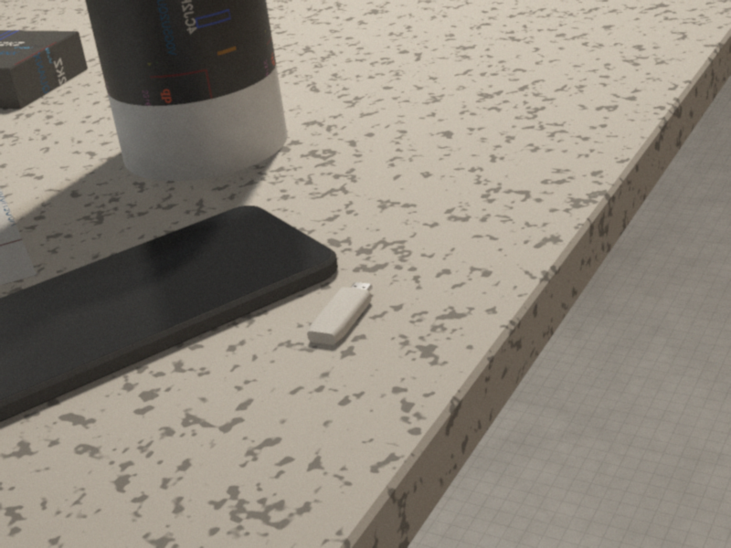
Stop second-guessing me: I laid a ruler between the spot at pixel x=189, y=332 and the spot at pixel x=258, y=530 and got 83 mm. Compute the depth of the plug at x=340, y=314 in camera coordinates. 306 mm
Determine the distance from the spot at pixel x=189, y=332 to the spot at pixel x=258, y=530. 83 mm
